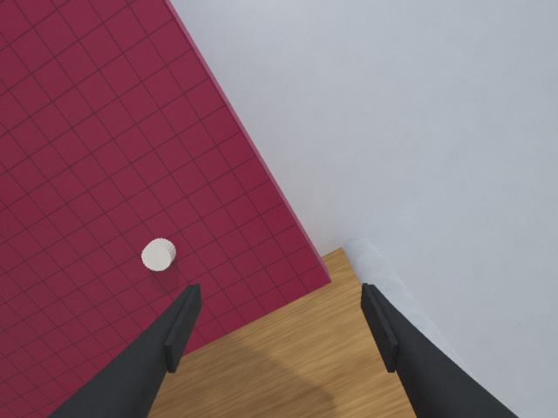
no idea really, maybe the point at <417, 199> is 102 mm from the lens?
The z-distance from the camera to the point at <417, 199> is 889 mm.
